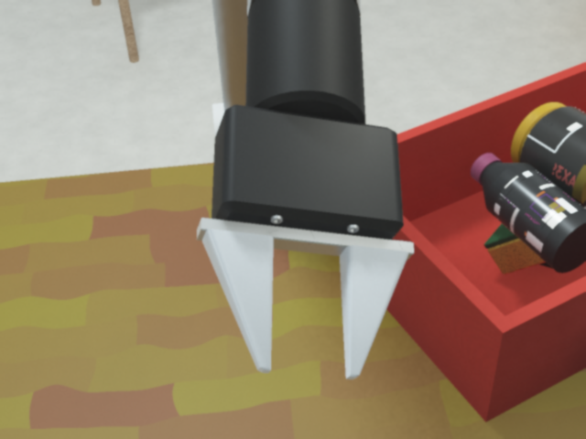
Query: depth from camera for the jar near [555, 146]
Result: around 81 centimetres
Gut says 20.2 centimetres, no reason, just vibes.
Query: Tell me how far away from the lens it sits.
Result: around 81 centimetres
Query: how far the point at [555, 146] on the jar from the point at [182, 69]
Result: around 173.6 centimetres
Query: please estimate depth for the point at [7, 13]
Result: around 269.8 centimetres
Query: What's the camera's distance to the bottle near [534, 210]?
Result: around 76.7 centimetres
